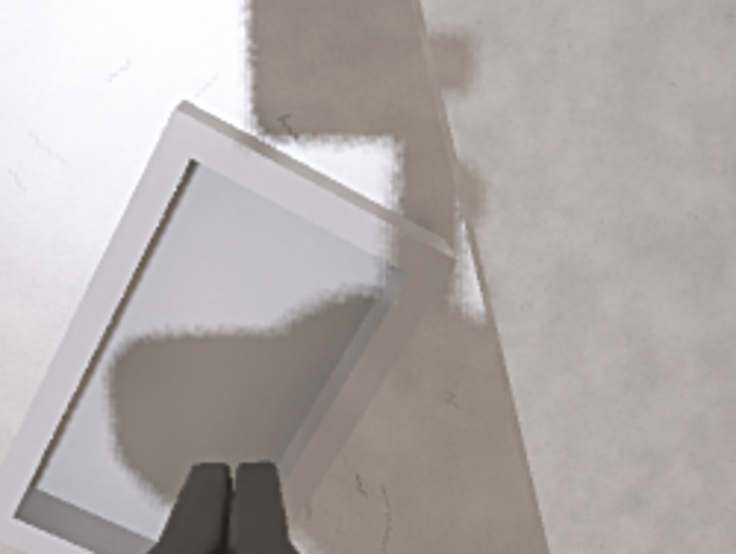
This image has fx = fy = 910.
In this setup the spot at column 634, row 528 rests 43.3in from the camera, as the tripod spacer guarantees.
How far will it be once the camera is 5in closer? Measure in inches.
38.3in.
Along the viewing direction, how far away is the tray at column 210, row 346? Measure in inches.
8in.
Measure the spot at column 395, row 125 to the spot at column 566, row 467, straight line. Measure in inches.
36.9in.
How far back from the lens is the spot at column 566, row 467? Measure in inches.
42in.
